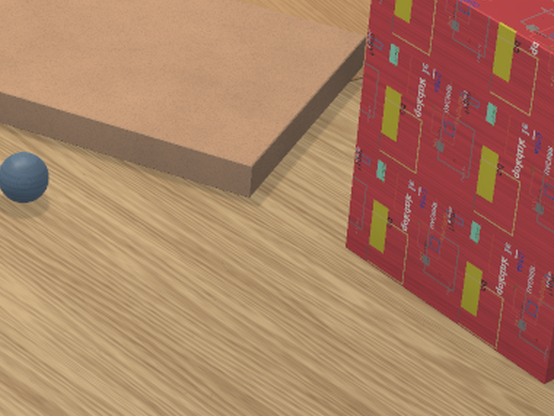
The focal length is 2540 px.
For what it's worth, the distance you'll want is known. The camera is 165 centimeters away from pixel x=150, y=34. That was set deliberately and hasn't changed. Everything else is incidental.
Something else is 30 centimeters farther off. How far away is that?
195 centimeters
